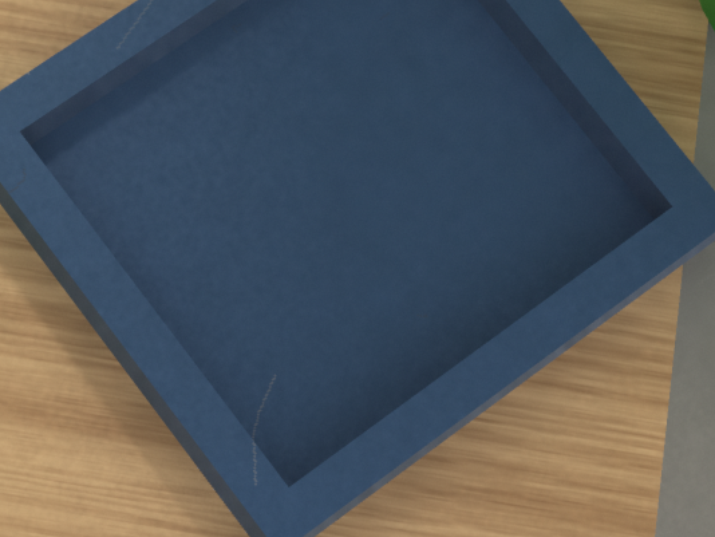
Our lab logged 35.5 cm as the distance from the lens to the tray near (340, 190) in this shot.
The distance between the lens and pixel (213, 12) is 35.6 cm.
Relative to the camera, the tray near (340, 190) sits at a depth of 35.5 cm.
